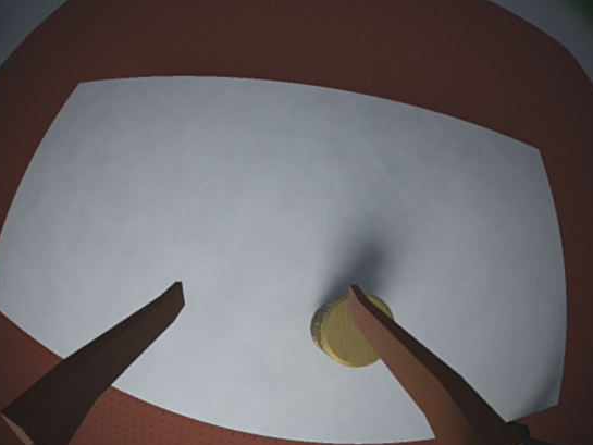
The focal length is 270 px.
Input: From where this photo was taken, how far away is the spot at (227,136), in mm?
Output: 435
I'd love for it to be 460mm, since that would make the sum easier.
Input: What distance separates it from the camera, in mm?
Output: 435
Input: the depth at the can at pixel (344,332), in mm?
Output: 235
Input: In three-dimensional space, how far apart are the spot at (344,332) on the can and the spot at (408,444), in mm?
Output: 1013
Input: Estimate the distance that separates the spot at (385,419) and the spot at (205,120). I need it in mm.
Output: 562
